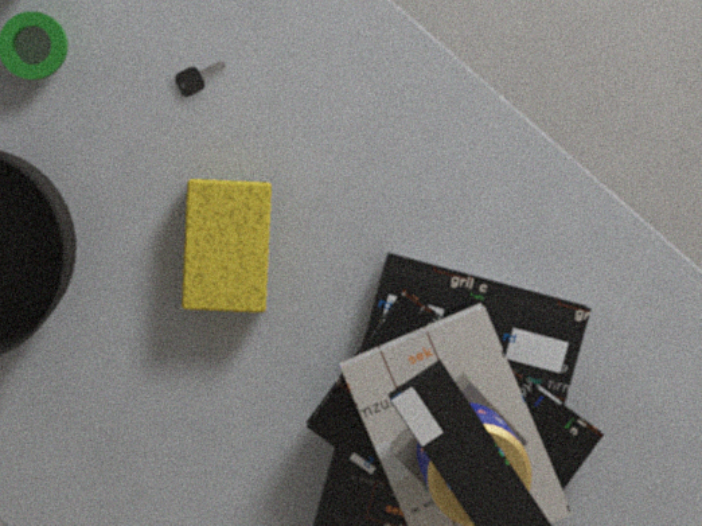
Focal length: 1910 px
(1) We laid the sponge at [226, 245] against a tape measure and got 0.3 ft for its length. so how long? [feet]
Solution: 0.3 ft.
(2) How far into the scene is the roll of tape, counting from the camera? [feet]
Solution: 4.4 ft.
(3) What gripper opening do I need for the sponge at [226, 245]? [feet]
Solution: 0.2 ft.
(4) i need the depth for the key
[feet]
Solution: 4.5 ft.
